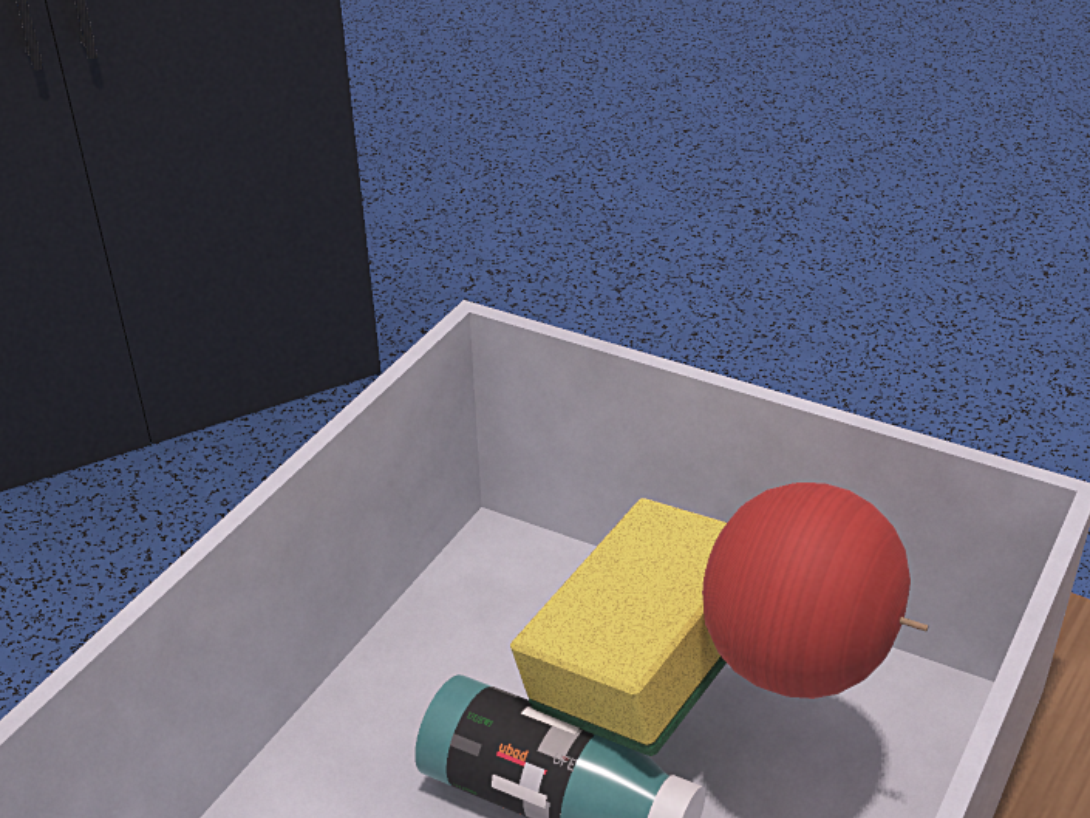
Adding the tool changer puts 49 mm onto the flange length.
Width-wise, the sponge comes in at 70 mm.
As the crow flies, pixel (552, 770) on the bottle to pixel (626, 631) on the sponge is 64 mm.
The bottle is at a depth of 595 mm.
